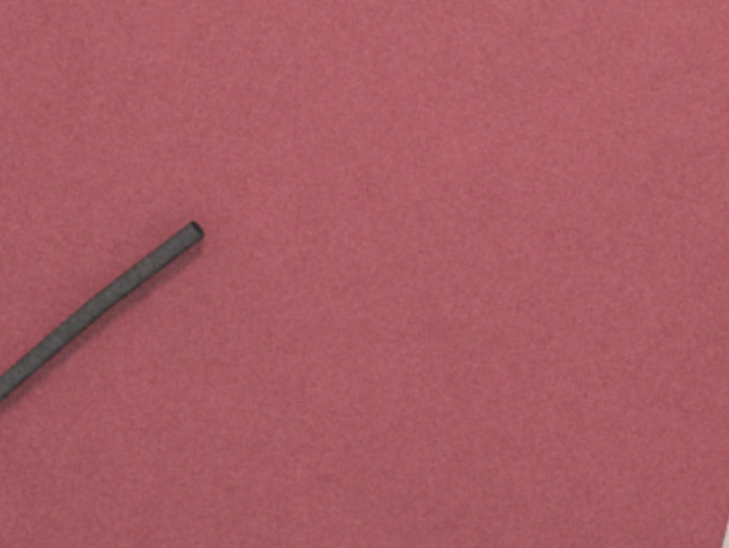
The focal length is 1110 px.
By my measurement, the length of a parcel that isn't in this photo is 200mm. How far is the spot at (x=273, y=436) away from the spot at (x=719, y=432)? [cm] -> 14.7
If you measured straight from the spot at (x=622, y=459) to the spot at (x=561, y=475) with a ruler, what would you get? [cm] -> 2.1
